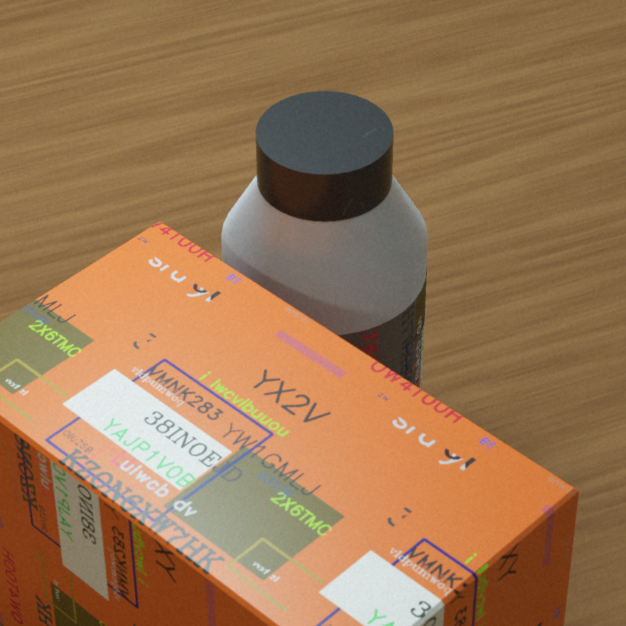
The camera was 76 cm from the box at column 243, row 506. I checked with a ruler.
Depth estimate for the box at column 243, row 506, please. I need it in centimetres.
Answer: It's 76 cm away.
